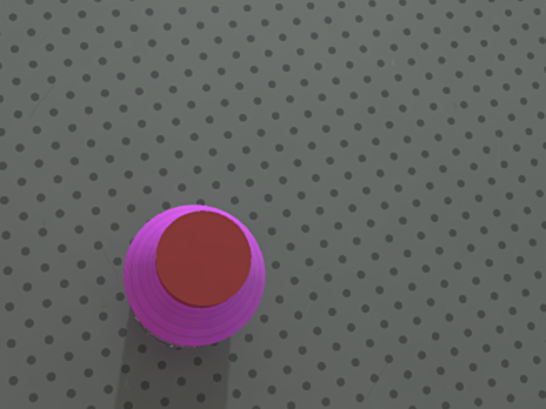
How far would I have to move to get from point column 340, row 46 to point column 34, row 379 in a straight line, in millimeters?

250

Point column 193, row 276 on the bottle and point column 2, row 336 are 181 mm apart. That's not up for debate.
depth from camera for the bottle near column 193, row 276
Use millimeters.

217

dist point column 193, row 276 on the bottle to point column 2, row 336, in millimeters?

181

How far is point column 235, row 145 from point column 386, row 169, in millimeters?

87

